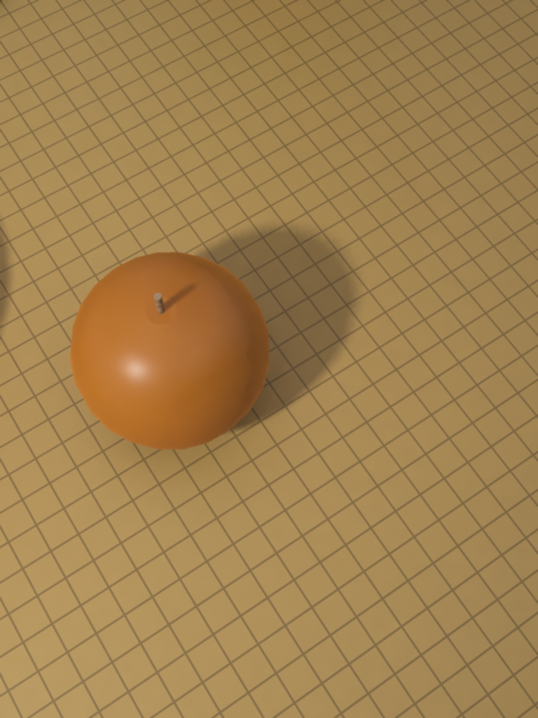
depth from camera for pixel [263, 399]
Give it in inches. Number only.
13

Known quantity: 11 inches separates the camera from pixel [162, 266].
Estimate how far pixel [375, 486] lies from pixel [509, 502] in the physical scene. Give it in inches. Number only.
2

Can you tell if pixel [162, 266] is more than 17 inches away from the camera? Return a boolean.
false

